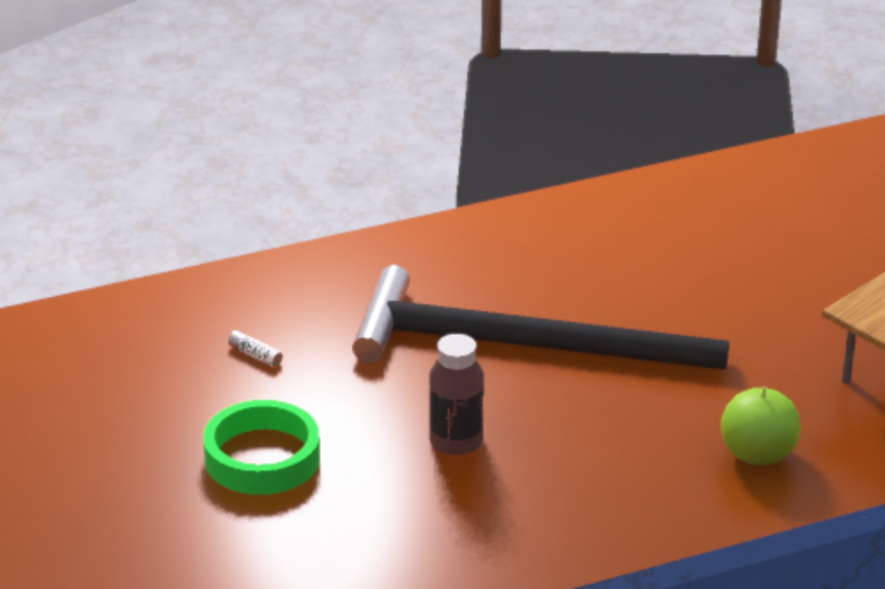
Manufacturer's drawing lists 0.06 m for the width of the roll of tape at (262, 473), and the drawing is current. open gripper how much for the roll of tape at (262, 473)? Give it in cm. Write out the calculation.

True size = 6.0 cm, as given
No estimate is needed, so the answer is 6.0 cm.
